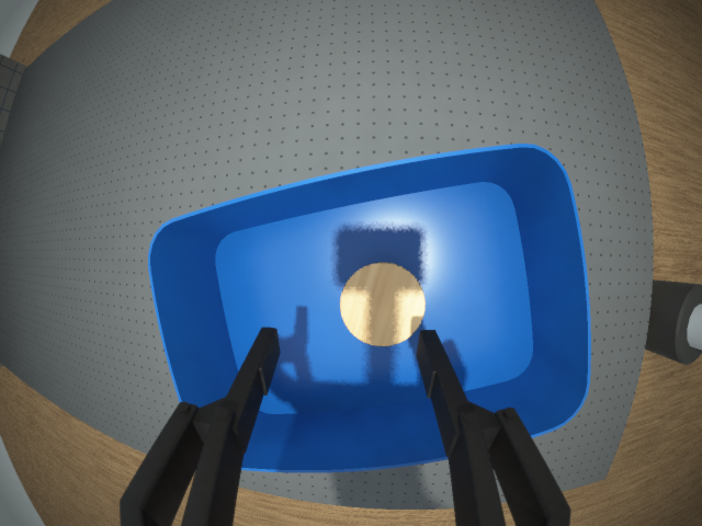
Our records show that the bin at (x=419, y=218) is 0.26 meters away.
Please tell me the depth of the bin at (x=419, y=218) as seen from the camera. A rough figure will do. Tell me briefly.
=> The stated value is 0.26 meters.
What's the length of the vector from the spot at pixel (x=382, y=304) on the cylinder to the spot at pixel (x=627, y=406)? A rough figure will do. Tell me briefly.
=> It comes to 0.34 meters.
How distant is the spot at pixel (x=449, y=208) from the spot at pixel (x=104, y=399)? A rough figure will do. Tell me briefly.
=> I get 0.52 meters.
